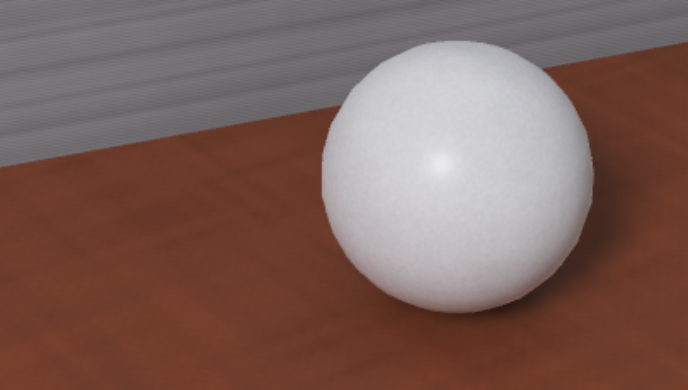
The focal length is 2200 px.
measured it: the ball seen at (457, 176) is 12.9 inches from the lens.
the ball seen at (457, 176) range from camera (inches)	12.9
